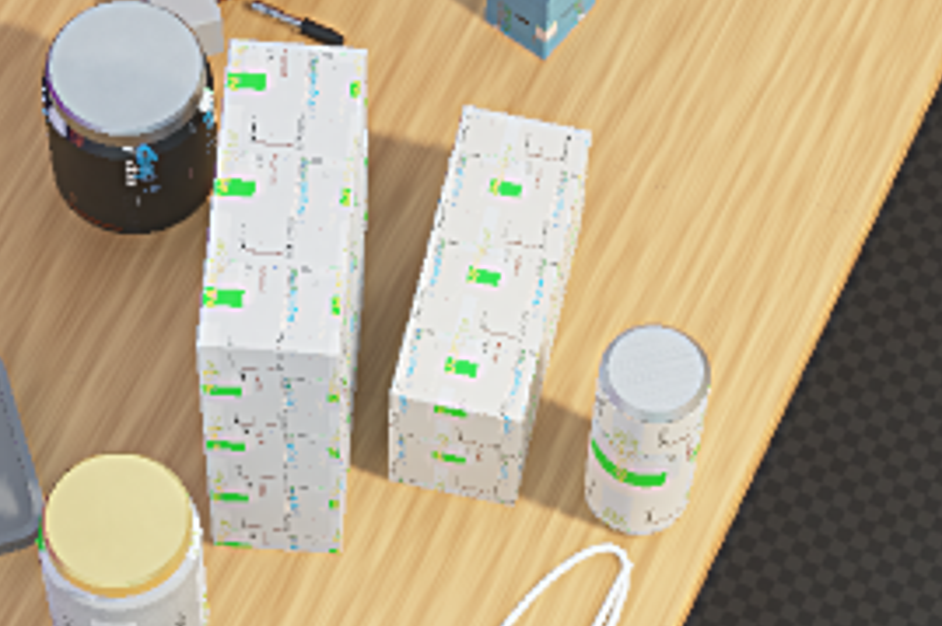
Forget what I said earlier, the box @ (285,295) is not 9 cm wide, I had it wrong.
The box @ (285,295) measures 7 cm across.
